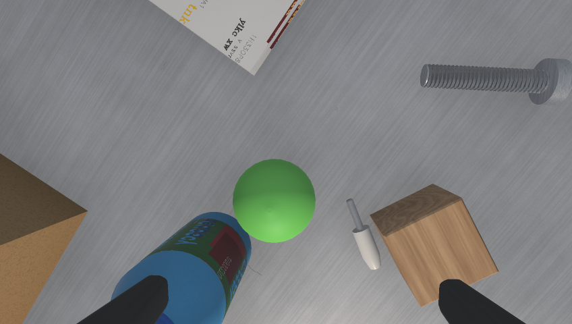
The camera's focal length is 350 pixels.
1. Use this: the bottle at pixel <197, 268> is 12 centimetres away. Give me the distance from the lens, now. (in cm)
12
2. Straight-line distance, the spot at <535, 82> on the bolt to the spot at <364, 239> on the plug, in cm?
10.2
